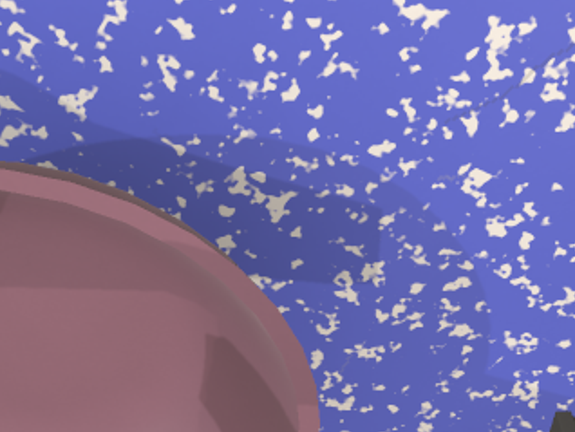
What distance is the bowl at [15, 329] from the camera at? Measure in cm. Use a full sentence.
The camera is separated from the bowl at [15, 329] by 15.1 cm.

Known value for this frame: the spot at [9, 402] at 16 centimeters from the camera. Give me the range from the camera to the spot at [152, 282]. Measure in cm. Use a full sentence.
The camera is separated from the spot at [152, 282] by 14.6 cm.

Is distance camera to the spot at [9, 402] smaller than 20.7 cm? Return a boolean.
true

